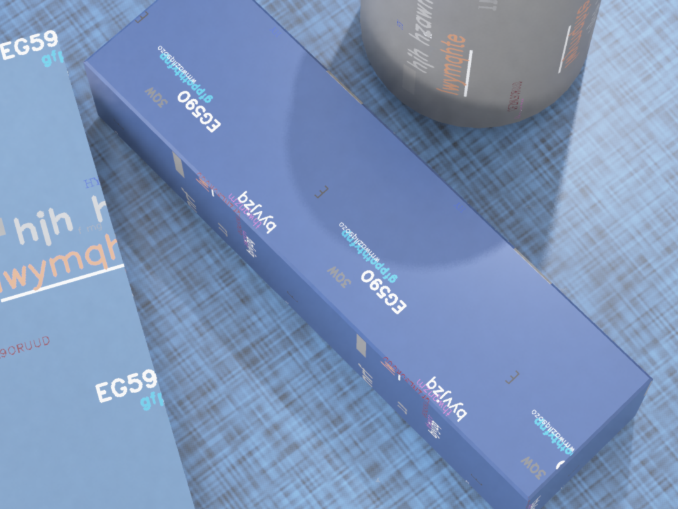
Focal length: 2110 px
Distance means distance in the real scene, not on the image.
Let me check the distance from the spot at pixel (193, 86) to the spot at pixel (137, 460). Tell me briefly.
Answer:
Straight line: 104 millimetres.
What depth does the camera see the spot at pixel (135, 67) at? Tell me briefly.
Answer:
About 584 millimetres from the camera.
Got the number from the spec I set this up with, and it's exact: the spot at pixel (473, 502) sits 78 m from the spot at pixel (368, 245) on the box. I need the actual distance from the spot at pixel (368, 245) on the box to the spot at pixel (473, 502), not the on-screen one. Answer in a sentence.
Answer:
I think there's been a mix-up: it looks like 78 millimetres, not 78 m.
